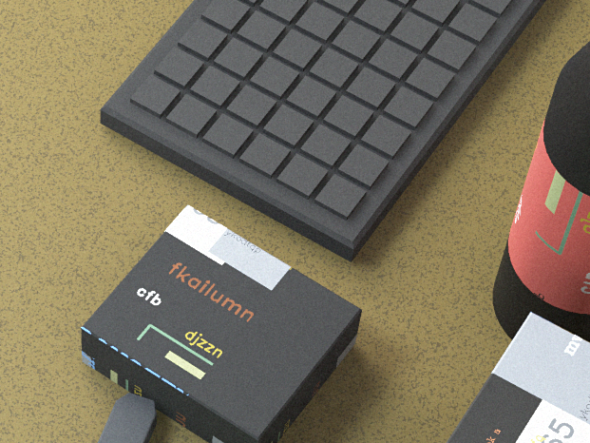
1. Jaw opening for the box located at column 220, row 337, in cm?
9
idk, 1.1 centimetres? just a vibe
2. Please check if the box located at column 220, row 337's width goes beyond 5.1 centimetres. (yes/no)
Yes.
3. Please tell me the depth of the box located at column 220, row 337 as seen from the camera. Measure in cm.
79.3
